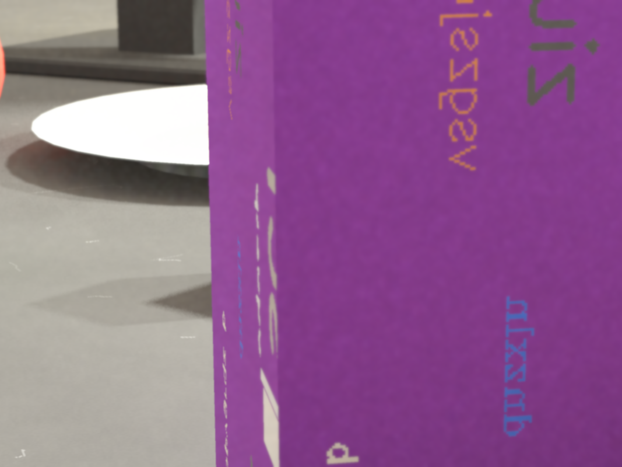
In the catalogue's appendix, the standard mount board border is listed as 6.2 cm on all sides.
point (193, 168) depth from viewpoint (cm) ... 61.8
